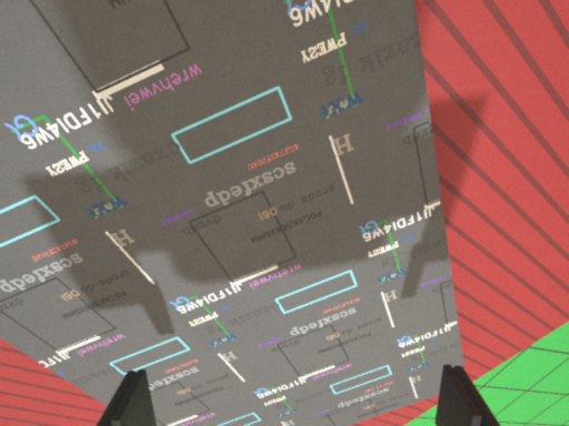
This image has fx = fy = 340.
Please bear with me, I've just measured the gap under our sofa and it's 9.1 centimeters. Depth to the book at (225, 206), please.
8.4 centimeters
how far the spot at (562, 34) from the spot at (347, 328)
10.2 centimeters
